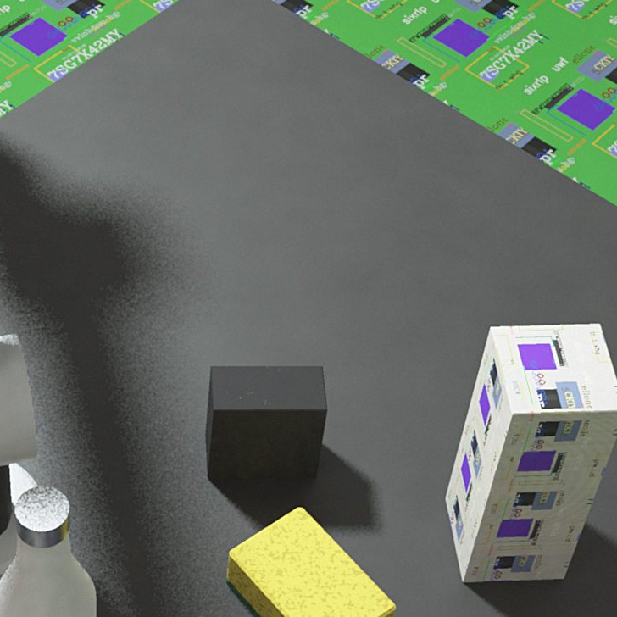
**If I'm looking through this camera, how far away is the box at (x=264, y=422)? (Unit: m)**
Roughly 1.21 meters.

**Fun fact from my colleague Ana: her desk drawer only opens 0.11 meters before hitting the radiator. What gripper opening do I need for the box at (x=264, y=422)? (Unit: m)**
Approximately 0.08 meters.

